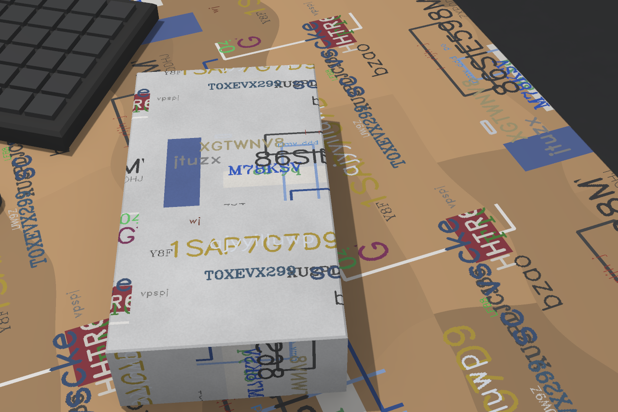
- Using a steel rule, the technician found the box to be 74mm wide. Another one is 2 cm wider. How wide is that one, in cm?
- 9.4 cm
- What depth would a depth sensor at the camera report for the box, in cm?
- 30.8 cm
